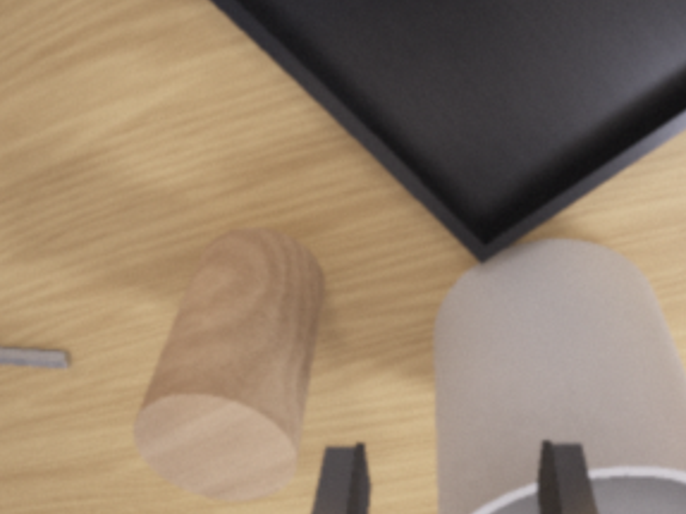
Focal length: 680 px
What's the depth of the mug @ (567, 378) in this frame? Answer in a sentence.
It's about 15.5 cm away.
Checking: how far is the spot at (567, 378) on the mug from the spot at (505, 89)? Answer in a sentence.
I'd say 7.7 cm.
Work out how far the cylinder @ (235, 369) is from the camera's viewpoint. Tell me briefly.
16.2 cm from the camera.
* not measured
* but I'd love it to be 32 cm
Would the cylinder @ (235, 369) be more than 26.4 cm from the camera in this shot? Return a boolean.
False
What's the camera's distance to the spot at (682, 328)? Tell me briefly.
21.8 cm or so.
